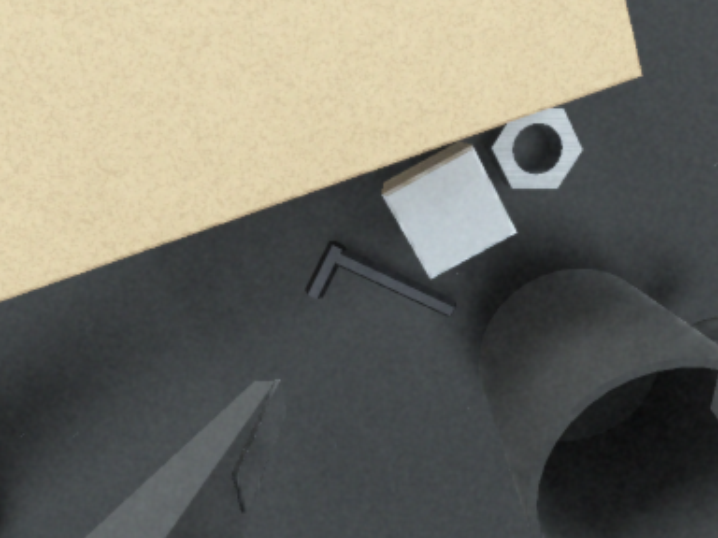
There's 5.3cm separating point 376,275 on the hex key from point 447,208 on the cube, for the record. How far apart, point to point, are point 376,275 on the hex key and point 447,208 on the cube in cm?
5.3cm
